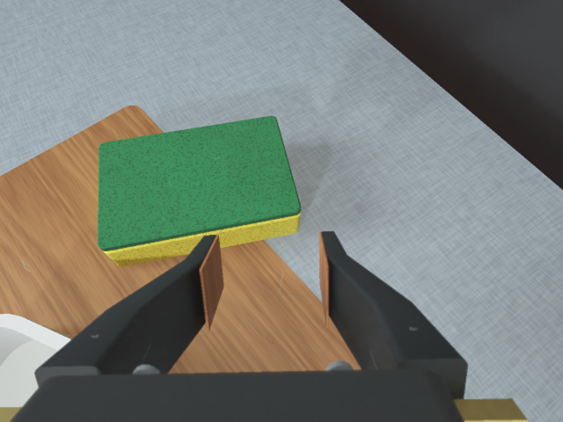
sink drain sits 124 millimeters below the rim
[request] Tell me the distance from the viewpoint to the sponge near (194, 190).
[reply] Roughly 216 millimeters
